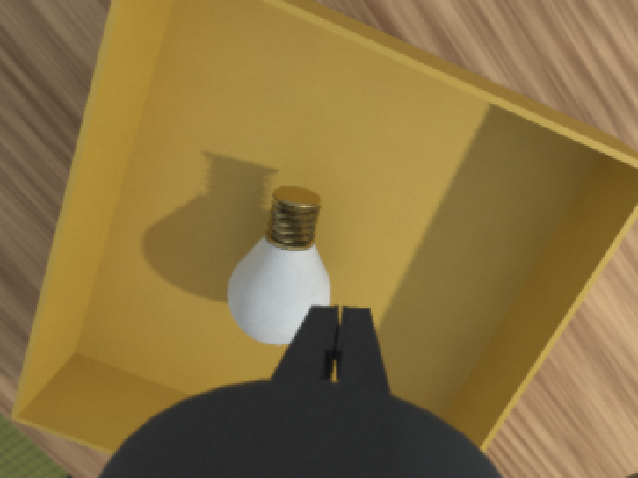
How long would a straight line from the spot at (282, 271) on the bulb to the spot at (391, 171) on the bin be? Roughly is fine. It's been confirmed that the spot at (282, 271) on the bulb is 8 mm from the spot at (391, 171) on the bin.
8 mm can't be right. It looks like about 8 centimetres.
